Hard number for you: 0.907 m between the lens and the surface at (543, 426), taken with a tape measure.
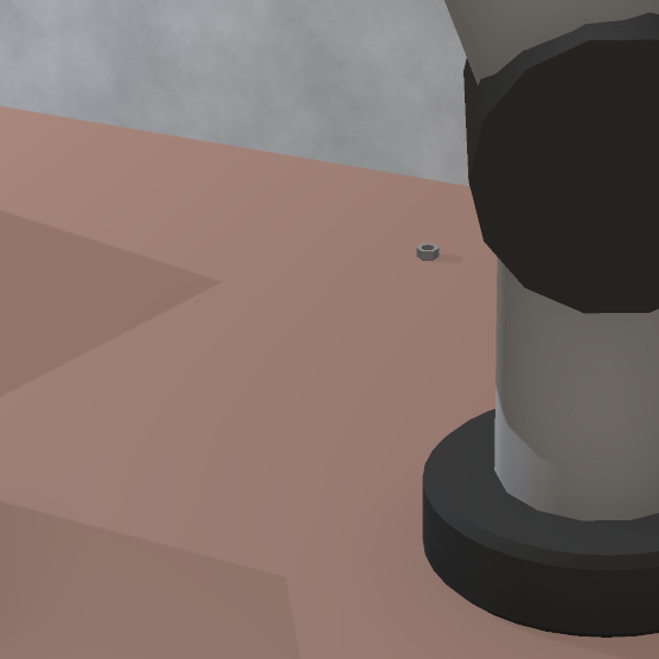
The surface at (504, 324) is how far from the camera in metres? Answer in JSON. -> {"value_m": 0.912}
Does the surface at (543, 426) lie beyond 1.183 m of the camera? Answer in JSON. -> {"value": false}
